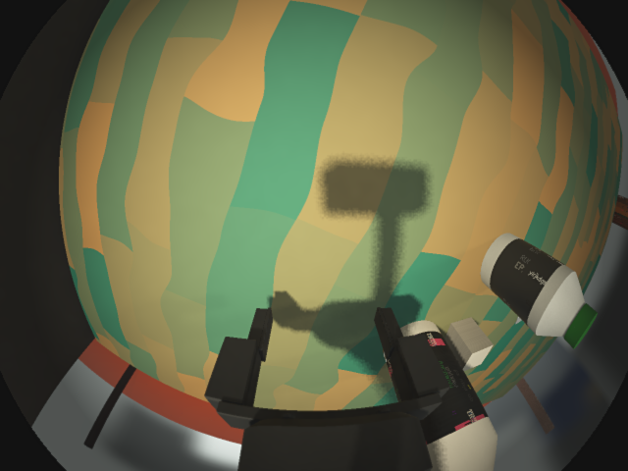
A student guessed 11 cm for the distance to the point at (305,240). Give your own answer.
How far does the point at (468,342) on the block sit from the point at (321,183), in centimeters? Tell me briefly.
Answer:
I get 19 cm.
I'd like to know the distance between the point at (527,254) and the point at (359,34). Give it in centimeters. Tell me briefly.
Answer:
Roughly 20 cm.
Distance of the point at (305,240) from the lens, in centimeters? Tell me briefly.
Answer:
It's roughly 14 cm from the lens.
